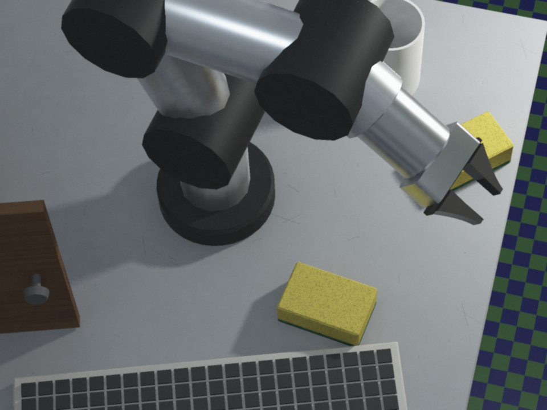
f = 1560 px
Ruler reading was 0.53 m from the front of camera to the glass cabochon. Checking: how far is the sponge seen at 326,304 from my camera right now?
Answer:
1.76 m
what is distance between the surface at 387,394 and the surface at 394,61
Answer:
0.4 m
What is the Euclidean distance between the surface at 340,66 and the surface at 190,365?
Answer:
0.42 m
